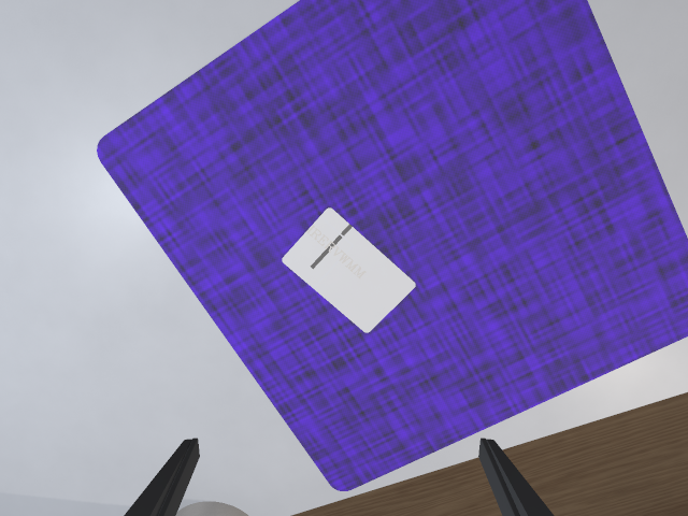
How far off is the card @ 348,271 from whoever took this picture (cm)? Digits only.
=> 33.7
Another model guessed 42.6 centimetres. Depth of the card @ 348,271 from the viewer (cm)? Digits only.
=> 33.7
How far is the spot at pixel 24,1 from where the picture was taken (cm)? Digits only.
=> 29.7
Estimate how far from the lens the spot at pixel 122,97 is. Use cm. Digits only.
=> 31.1
